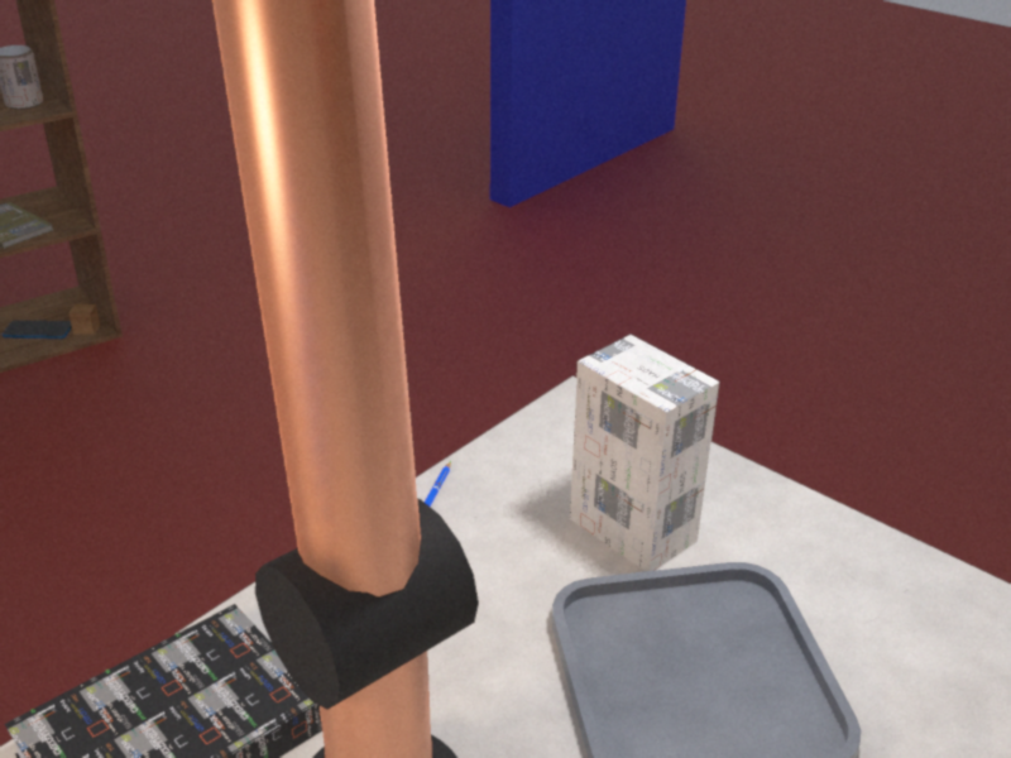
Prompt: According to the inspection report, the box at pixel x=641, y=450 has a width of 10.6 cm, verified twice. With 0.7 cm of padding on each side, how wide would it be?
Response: 12 cm

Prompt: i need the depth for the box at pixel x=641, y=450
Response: 87.5 cm

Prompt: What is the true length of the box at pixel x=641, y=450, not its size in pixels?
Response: 17.1 cm

